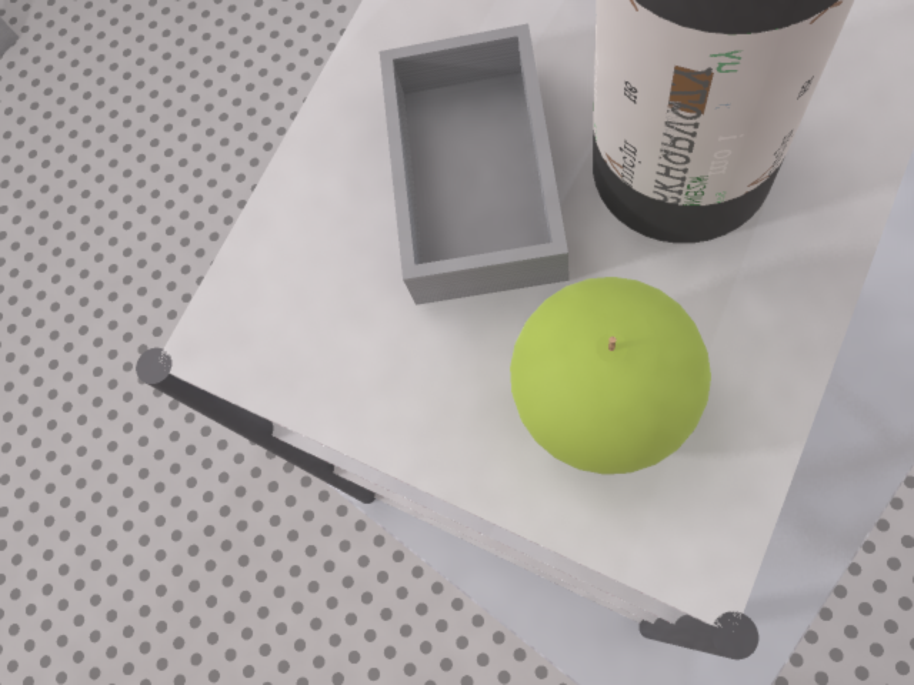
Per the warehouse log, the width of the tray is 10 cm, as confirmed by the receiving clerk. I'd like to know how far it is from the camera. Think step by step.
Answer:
Physical size = 10.0 cm (as stated)
Edges: (393, 178), (549, 151)
Apparent size = √((549 − 393)² + (178 − 151)²) = 158 px
Focal length ≈ 860 px
Distance from the camera = focal length × physical size ÷ apparent size = 860 × 10.0 ÷ 158 = 54.4 cm
